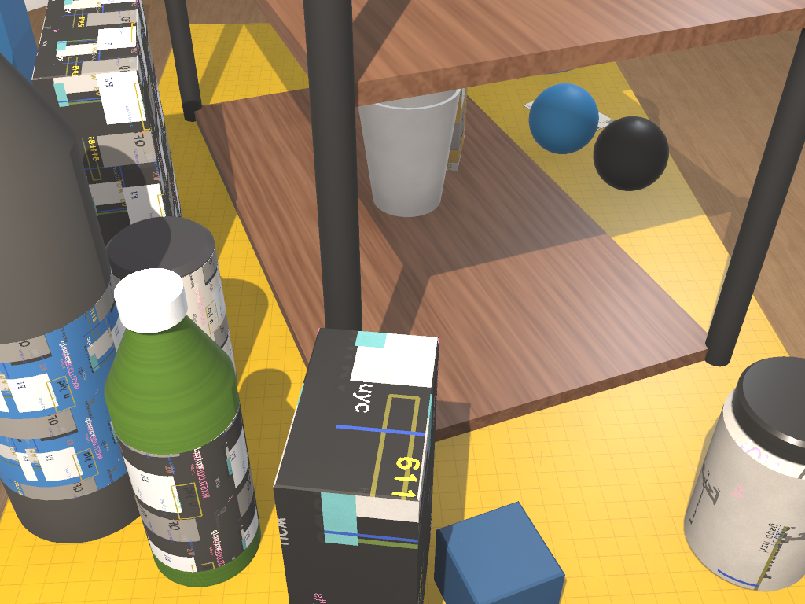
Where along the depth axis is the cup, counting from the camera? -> approximately 0.687 m
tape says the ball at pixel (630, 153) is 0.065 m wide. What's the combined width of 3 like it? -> 0.195 m
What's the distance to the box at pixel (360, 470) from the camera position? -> approximately 0.343 m
